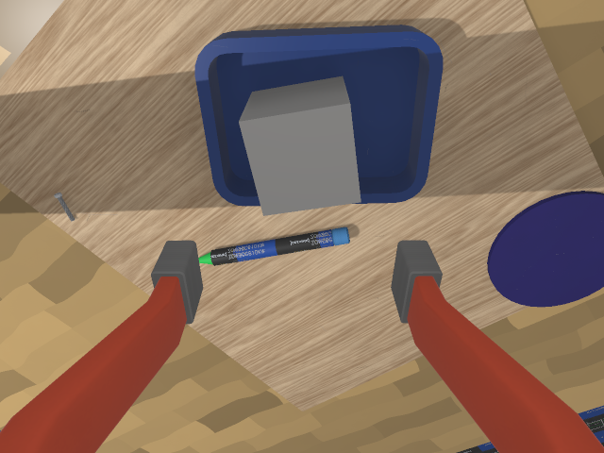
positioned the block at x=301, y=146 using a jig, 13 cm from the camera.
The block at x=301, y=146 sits 13 cm from the camera.
